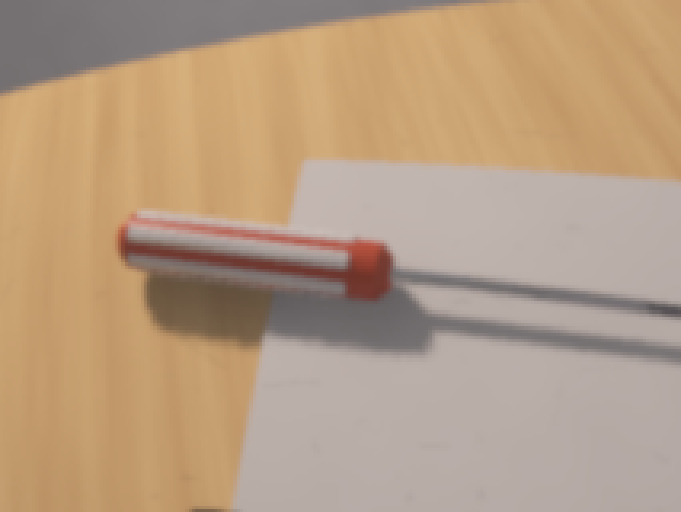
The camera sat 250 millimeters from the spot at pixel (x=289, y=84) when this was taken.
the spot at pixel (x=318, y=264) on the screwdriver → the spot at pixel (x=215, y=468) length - 53 millimeters.
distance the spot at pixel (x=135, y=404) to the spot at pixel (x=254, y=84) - 116 millimeters.
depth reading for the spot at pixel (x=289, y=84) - 250 millimeters.
